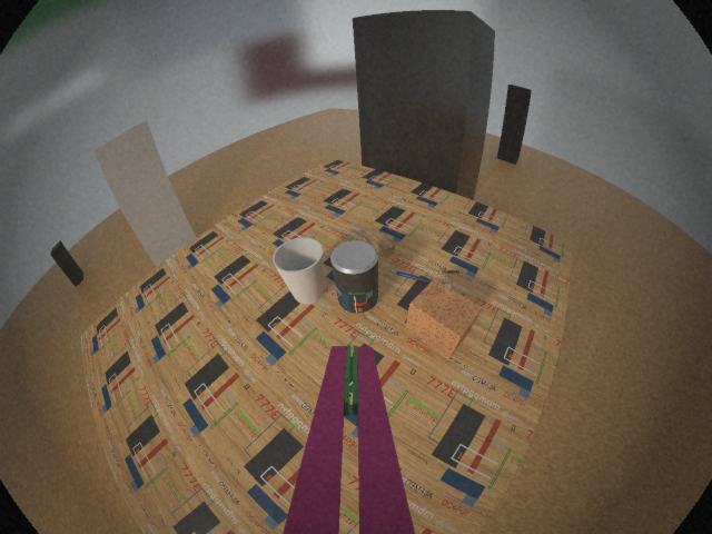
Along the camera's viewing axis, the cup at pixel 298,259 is 476 mm out.
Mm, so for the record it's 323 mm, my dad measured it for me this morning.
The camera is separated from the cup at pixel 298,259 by 323 mm.
